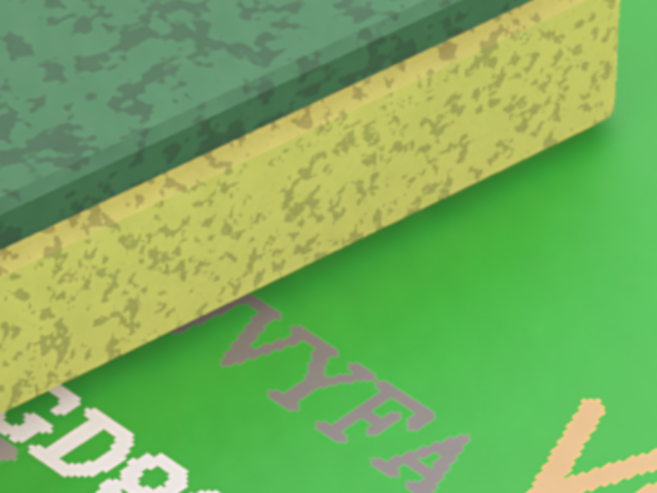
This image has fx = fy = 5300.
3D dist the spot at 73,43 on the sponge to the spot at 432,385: 45 millimetres.
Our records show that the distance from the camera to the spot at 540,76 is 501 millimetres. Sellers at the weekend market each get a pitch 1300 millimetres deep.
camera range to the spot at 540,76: 501 millimetres.
